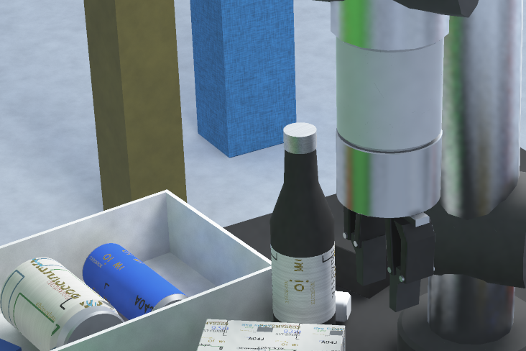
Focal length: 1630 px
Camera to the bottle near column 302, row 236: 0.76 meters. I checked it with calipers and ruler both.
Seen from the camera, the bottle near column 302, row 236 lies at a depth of 0.76 meters.
